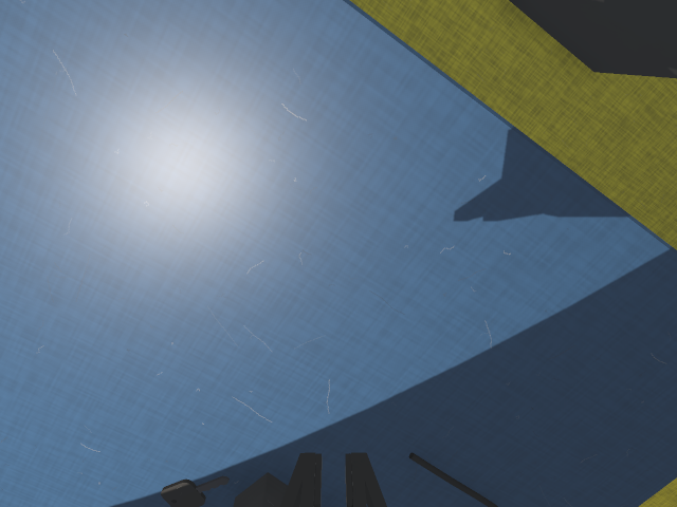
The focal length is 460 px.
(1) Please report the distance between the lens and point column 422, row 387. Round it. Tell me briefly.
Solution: I'd estimate 12 in.
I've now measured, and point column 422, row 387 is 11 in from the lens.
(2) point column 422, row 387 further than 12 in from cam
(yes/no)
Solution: no
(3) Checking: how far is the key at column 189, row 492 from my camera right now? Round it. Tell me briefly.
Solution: The depth is 12 in.
